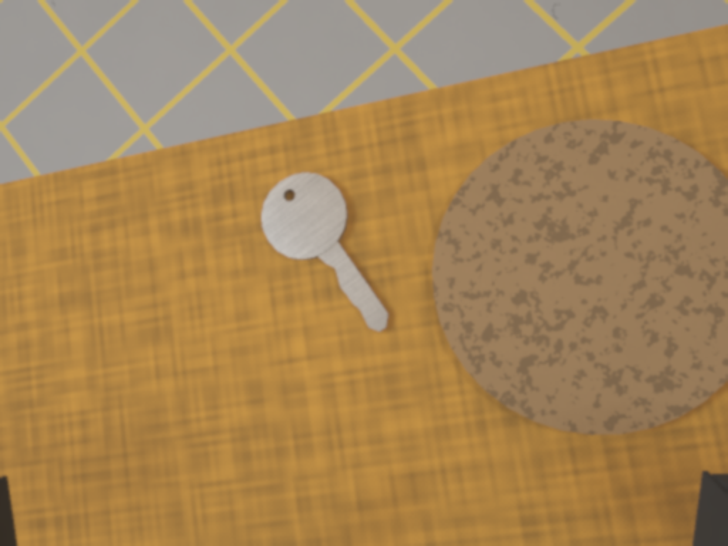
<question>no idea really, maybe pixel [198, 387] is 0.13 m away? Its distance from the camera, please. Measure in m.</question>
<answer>0.206 m</answer>
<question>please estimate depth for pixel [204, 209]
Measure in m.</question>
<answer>0.214 m</answer>
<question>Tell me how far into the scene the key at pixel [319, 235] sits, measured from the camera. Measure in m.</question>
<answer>0.202 m</answer>
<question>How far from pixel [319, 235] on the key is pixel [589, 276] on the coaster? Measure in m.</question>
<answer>0.081 m</answer>
